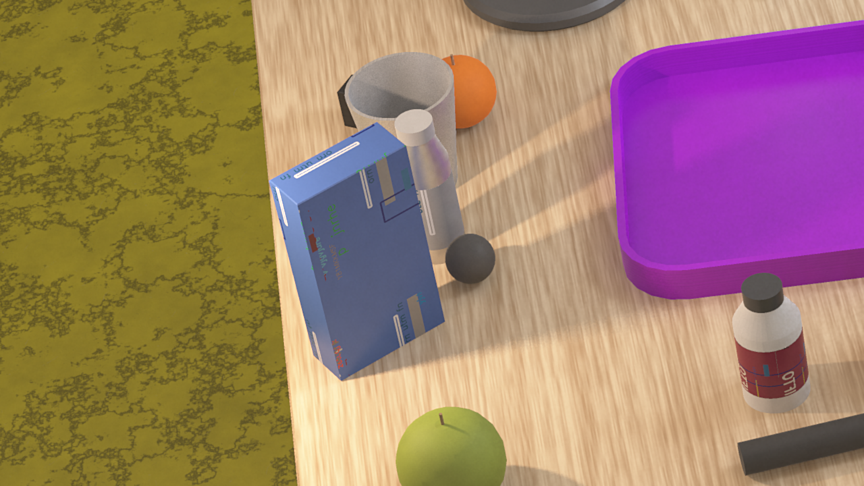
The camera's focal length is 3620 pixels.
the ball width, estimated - 0.04 m
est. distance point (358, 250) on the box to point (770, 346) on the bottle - 0.33 m
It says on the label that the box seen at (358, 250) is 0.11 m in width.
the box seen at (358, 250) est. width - 0.11 m
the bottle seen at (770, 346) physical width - 0.05 m
